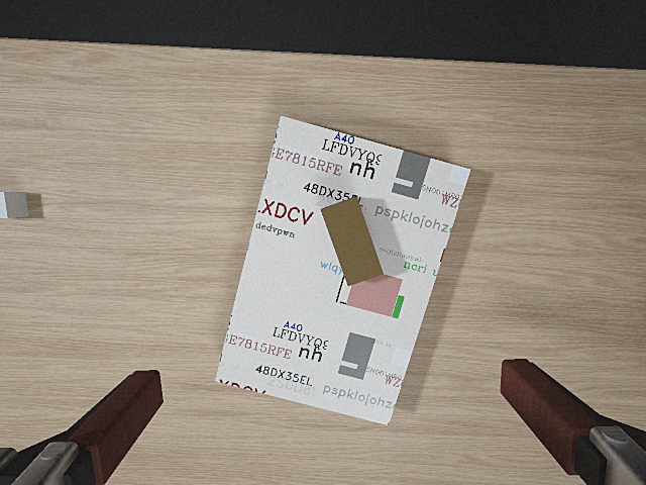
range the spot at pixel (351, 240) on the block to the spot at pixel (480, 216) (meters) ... 0.13
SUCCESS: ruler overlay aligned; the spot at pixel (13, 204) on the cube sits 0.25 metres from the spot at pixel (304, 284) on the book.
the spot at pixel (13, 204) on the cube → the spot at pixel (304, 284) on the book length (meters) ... 0.25
